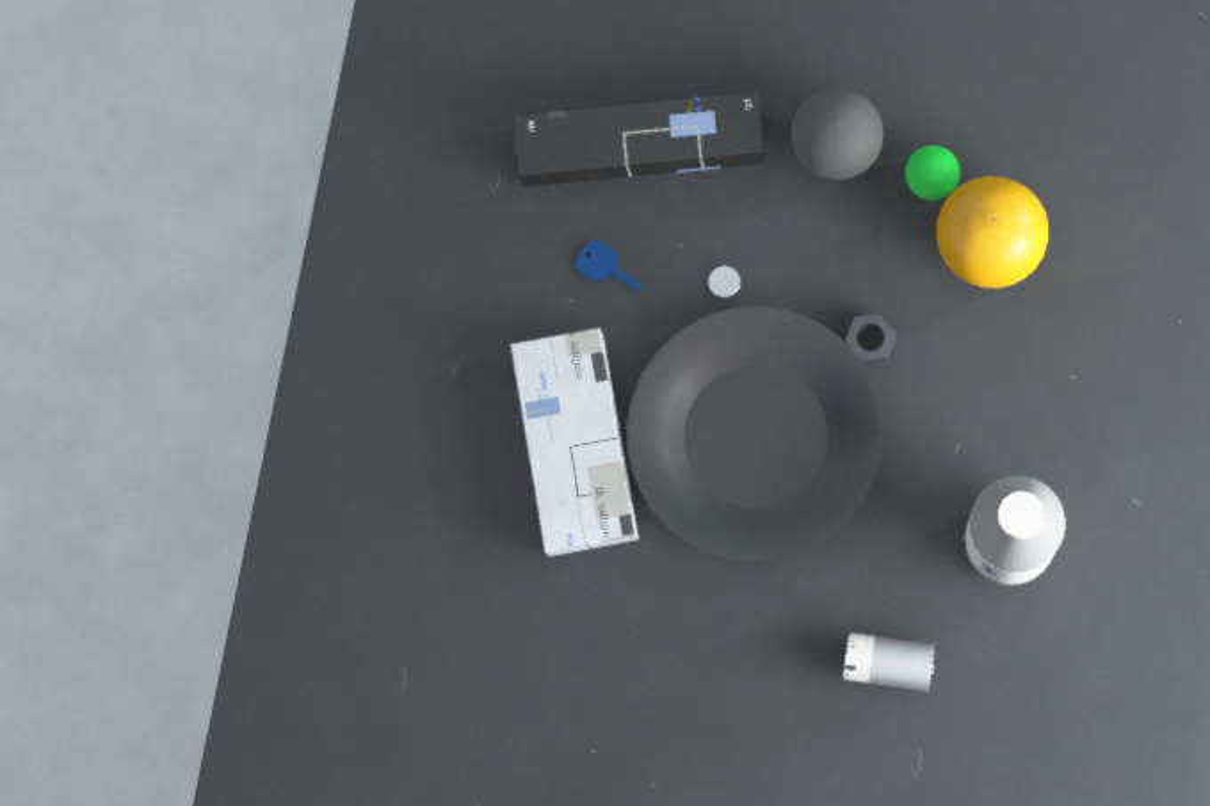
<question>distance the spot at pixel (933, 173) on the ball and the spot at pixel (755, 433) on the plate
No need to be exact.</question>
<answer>0.2 m</answer>
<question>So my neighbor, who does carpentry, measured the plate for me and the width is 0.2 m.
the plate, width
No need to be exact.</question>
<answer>0.2 m</answer>
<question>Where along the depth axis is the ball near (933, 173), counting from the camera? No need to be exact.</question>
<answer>2.2 m</answer>
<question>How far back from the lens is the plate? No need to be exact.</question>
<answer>2.2 m</answer>
